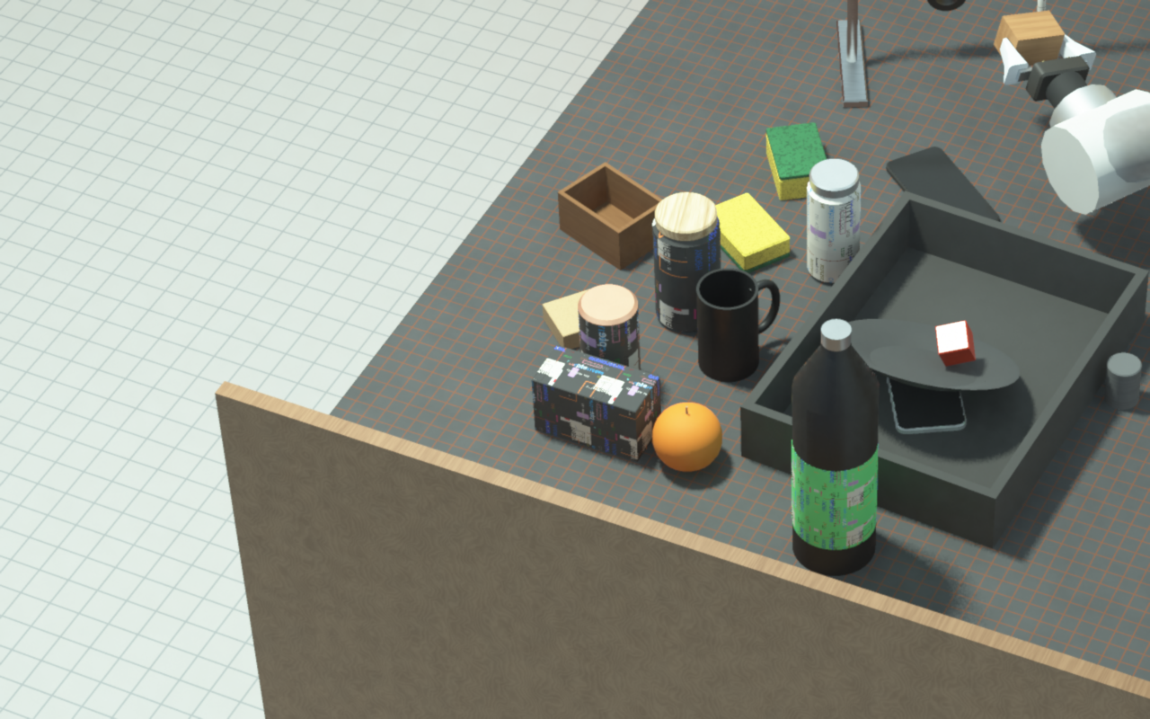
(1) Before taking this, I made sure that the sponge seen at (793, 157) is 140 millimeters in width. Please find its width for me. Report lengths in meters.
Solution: 0.14 m
